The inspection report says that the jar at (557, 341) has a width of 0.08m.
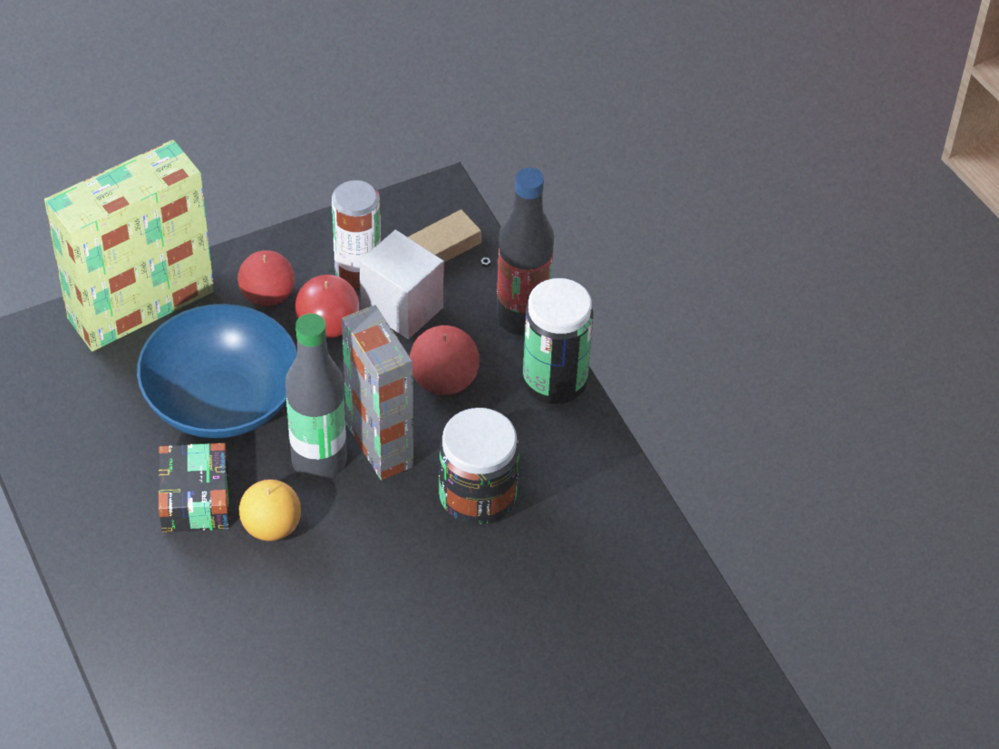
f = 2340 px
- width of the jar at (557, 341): 0.08m.
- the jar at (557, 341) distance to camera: 2.8m.
